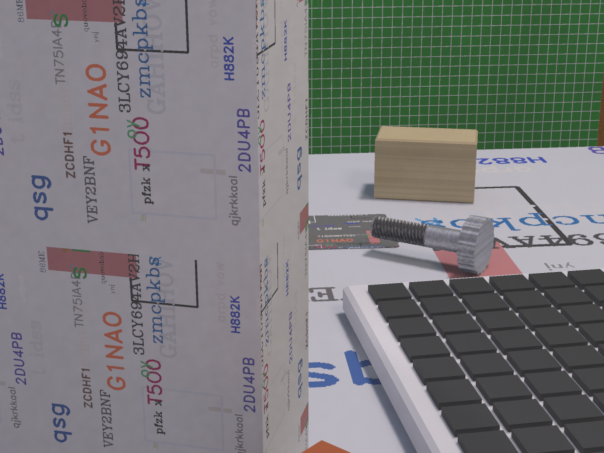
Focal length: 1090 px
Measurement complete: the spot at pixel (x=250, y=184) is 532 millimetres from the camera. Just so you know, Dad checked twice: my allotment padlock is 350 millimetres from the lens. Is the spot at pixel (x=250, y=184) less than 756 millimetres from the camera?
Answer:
yep
